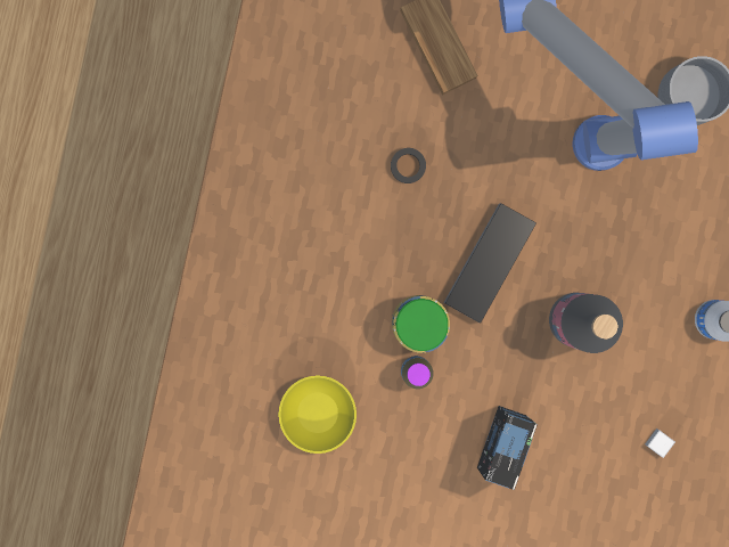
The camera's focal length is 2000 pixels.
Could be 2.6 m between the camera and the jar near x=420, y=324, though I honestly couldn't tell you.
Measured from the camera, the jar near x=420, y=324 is 2.65 m away.
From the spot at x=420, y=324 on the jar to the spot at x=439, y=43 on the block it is 0.39 m.
